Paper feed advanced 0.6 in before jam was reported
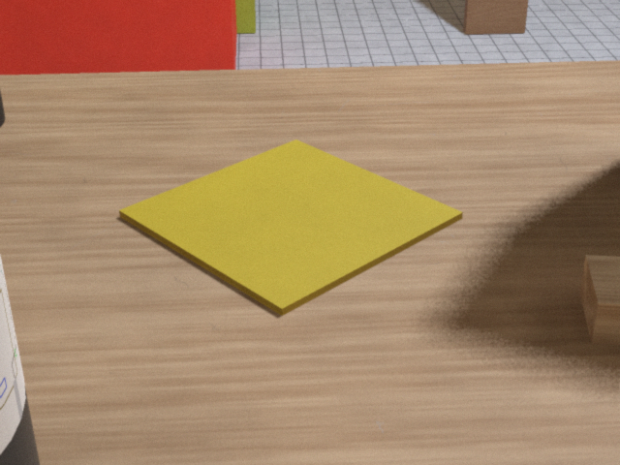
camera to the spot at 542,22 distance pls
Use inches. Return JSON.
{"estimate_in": 104.8}

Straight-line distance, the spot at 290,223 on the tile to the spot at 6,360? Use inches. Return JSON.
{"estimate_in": 7.3}

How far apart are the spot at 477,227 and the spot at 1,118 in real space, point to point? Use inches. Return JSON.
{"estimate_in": 9.8}

